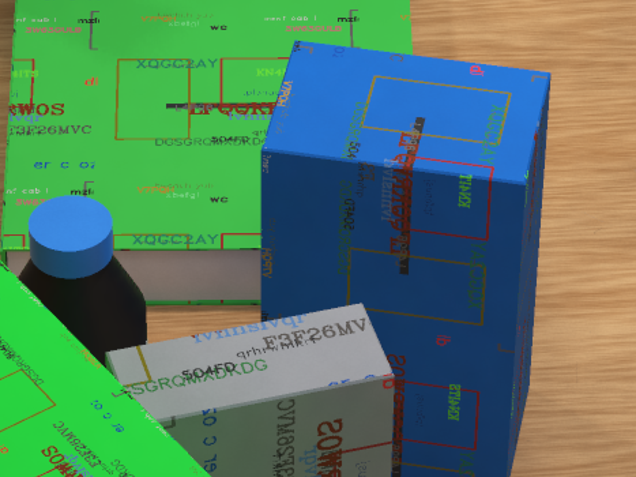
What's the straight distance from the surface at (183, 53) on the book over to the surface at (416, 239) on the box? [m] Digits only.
0.26
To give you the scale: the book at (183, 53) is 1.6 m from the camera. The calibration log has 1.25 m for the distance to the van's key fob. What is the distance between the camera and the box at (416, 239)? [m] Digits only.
1.37
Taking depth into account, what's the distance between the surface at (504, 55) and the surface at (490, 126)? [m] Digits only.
0.29
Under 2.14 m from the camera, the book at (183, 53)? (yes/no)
yes
